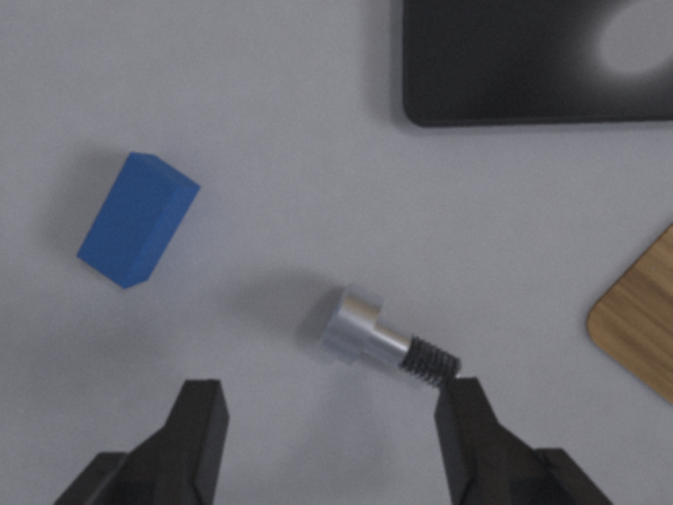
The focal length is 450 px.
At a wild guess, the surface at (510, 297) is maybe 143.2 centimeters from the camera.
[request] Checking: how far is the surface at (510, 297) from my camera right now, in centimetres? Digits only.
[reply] 18.5
